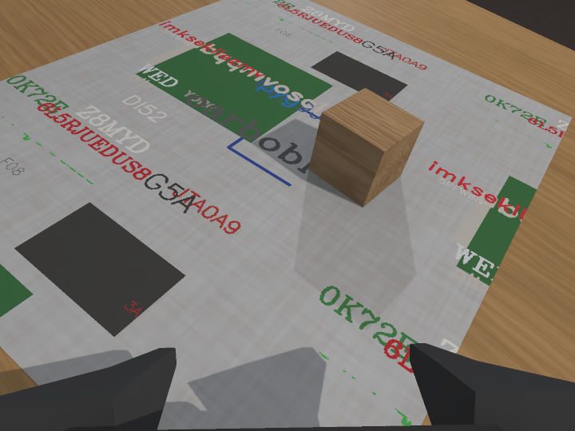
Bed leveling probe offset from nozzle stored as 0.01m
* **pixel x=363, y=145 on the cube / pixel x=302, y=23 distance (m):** 0.225
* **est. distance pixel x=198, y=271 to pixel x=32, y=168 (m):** 0.114
